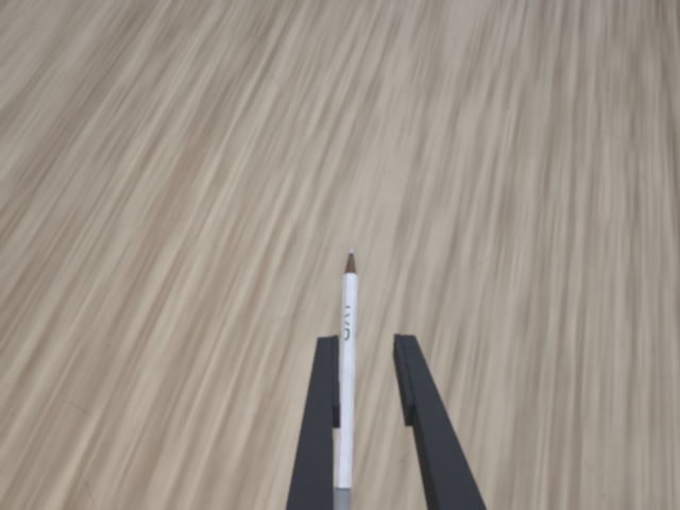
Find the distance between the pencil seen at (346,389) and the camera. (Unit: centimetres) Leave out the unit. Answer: 21
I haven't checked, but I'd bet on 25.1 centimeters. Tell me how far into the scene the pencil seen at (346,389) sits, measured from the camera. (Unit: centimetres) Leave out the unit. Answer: 21
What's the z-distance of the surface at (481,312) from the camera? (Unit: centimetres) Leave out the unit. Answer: 23.8
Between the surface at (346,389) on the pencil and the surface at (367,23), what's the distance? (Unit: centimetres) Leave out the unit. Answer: 25
